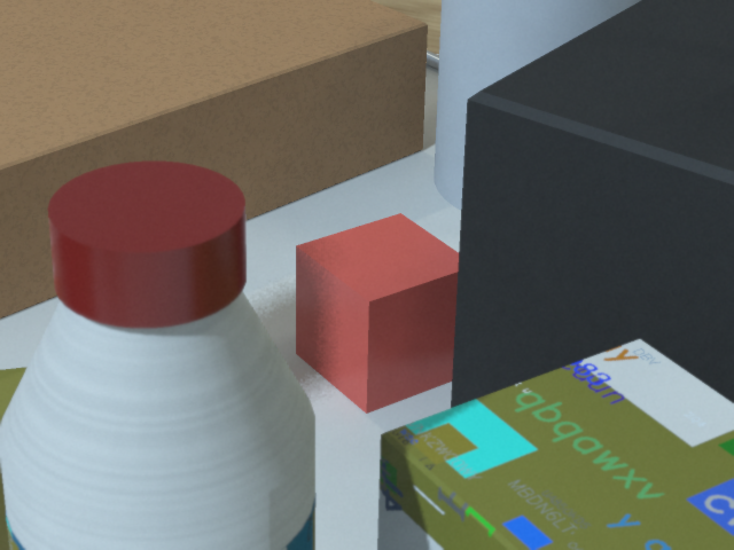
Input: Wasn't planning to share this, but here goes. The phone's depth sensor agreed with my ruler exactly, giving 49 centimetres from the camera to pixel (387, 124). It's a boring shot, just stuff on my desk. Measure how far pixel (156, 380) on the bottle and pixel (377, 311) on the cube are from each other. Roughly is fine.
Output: 16 centimetres.
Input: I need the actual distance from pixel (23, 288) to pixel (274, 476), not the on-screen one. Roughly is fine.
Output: 20 centimetres.
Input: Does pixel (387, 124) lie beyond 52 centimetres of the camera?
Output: No.
